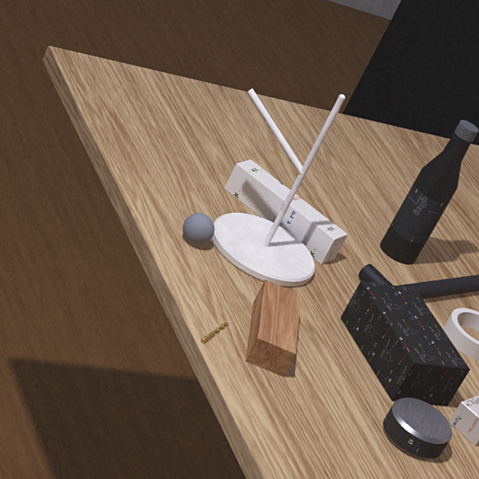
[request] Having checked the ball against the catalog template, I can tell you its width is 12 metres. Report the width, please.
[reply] Roughly 0.04 metres. The 12 metres figure must have the wrong number or unit.
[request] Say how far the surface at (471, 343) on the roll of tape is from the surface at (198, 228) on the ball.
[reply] 0.42 metres
